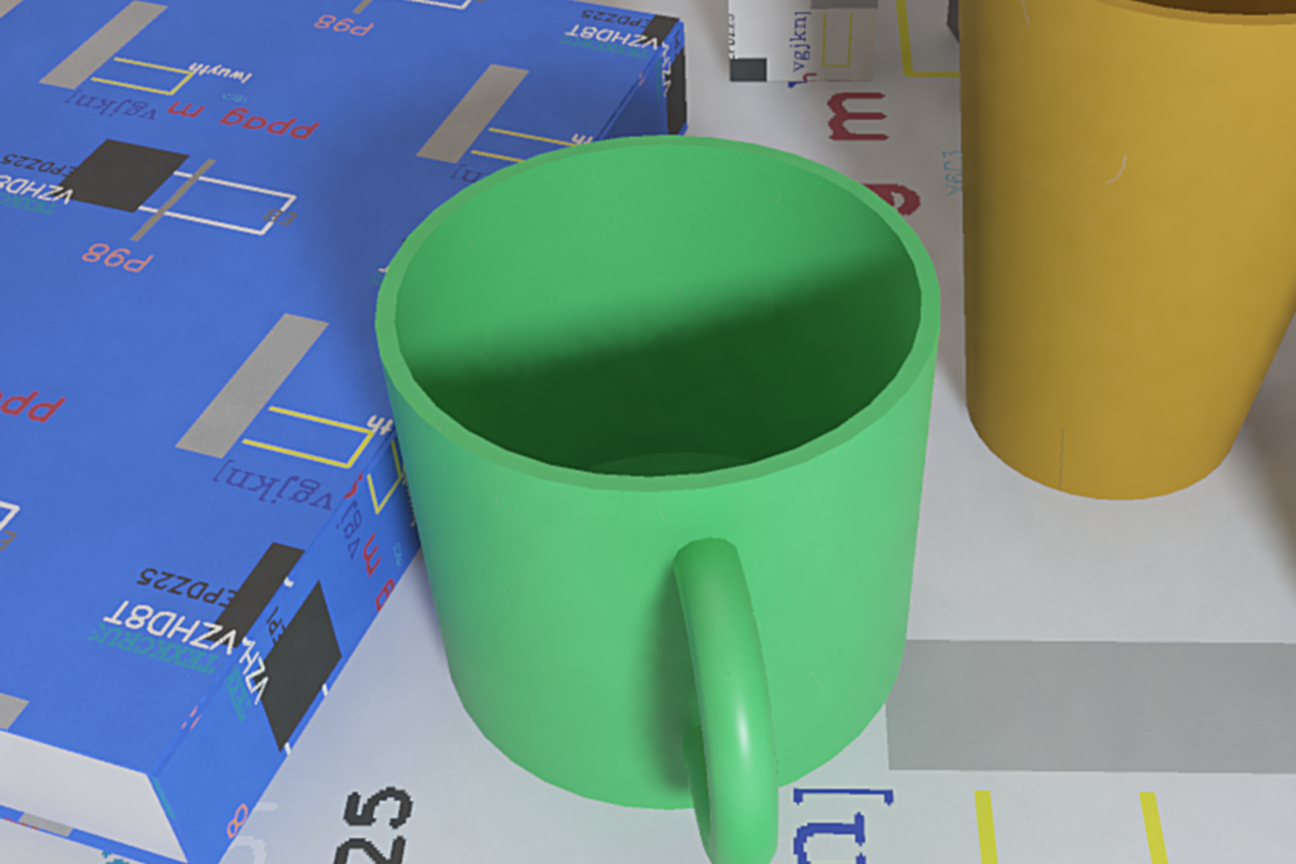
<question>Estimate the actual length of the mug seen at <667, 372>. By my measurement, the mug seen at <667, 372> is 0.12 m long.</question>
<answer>It's 0.12 m.</answer>
